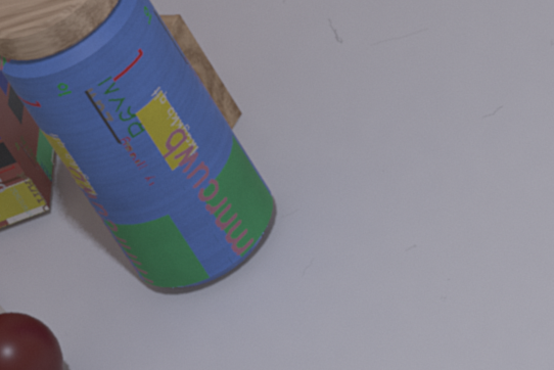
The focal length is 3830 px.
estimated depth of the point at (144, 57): 1.4 meters
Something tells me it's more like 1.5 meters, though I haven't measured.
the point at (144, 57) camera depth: 1.4 meters
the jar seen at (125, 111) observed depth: 1.4 meters
